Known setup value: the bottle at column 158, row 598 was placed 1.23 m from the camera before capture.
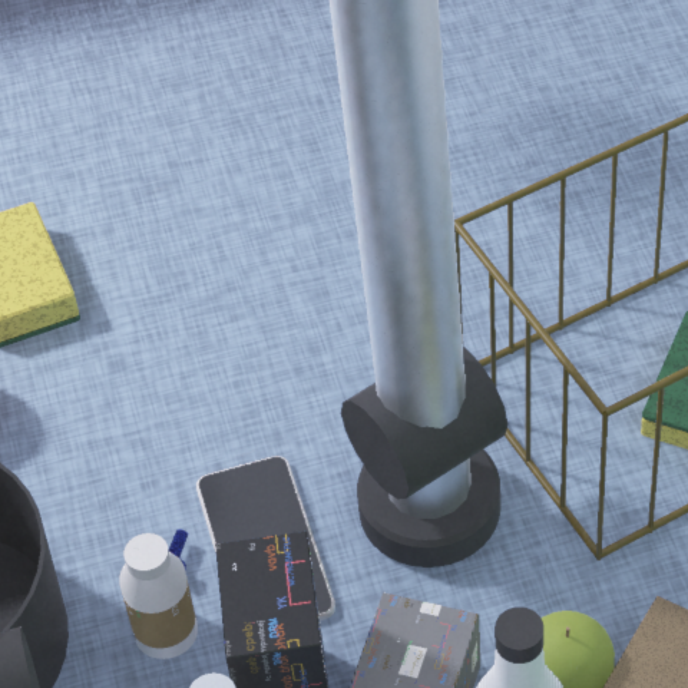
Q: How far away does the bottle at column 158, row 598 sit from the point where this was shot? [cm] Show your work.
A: Distance = 123.0 cm (from the question)
No estimate is needed, so the answer is 123.0 cm.
